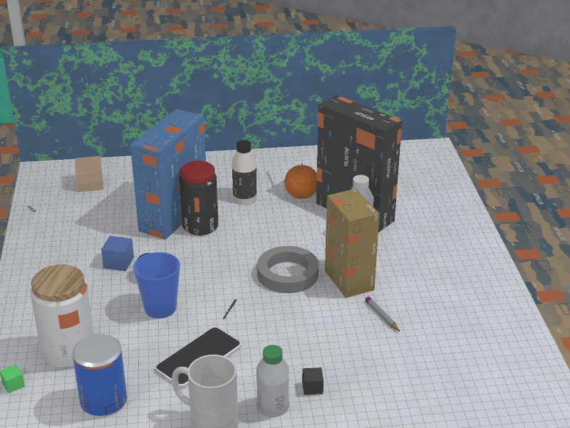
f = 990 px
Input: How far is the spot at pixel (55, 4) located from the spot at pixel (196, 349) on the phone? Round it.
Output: 327cm
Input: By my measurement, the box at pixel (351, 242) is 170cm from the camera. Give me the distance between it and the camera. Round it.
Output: 170cm
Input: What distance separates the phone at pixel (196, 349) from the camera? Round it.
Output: 164cm
